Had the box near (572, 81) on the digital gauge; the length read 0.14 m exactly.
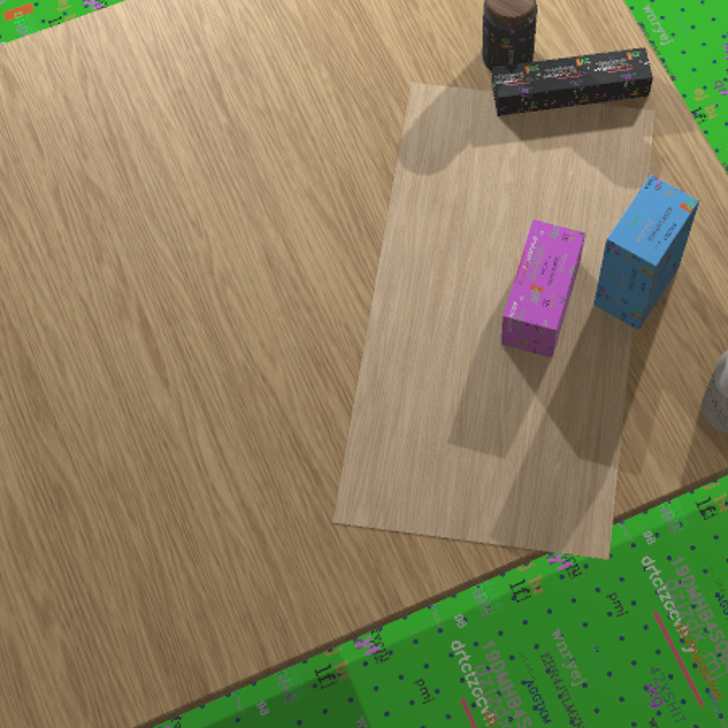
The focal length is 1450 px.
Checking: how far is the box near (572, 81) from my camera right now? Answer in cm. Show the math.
Physical span = 14.0 cm (from the question)
Endpoints: (493, 91), (651, 71)
Span in the image = sqrt((651 - 493)^2 + (91 - 71)^2) = 159 px
Distance = focal length * physical span / span in the image = 1450 * 14.0 / 159 = 127.7 cm
